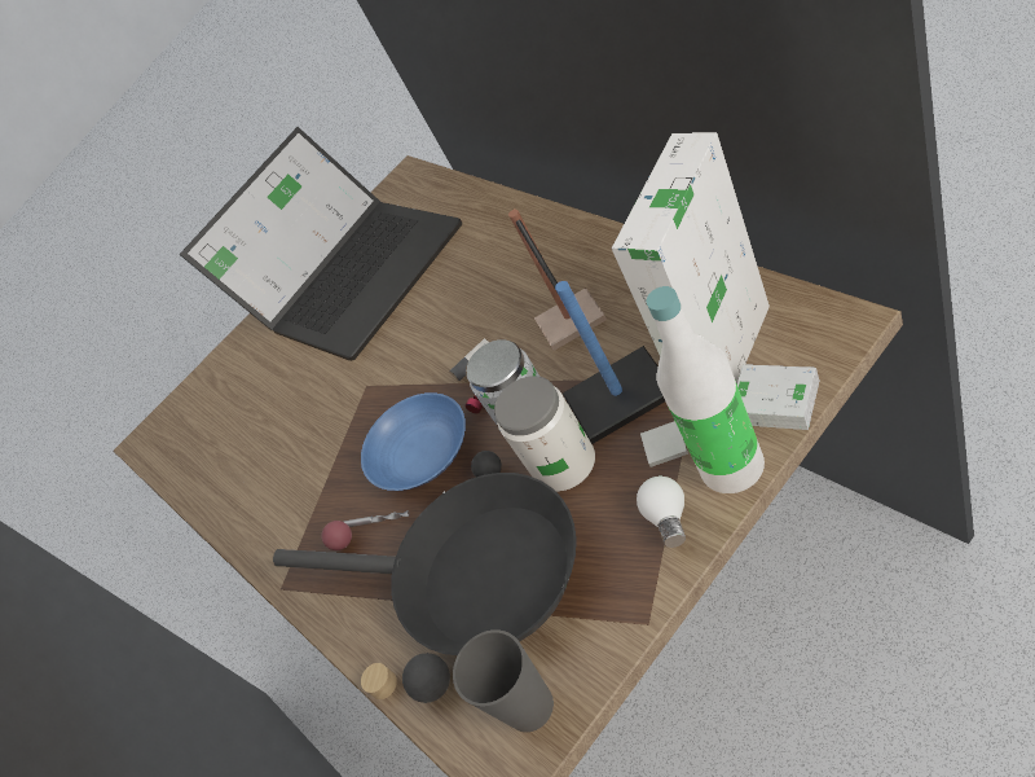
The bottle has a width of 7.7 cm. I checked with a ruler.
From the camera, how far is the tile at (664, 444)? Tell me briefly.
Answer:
126.2 cm.
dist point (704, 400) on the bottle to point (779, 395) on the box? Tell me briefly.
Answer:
20.4 cm
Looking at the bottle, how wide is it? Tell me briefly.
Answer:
7.7 cm wide.
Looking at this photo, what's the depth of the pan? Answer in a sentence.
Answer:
The camera is 127.3 cm from the pan.
